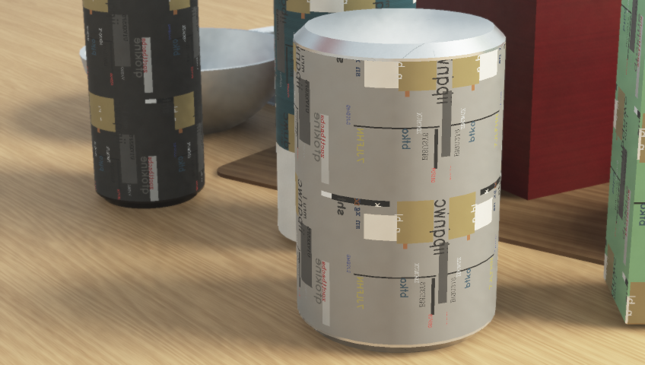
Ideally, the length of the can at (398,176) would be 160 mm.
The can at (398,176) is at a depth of 413 mm.
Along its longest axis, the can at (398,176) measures 125 mm.
